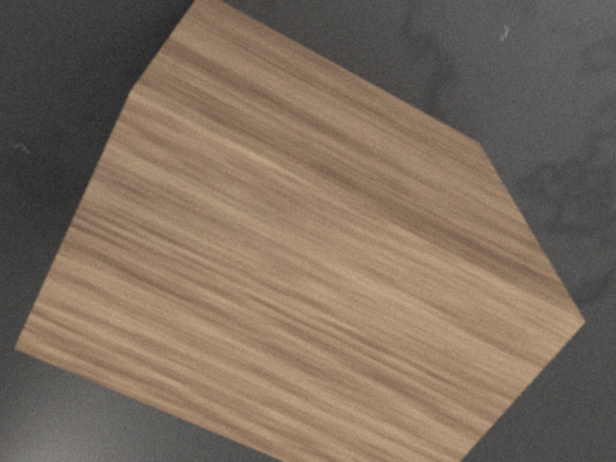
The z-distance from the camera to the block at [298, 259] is 10.4 cm.
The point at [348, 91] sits 15.1 cm from the camera.
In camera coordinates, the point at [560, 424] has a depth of 21.5 cm.
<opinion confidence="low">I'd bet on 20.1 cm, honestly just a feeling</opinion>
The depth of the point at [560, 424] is 21.5 cm.
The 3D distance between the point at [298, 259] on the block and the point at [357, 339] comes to 1.6 cm.
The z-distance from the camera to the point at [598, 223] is 18.5 cm.
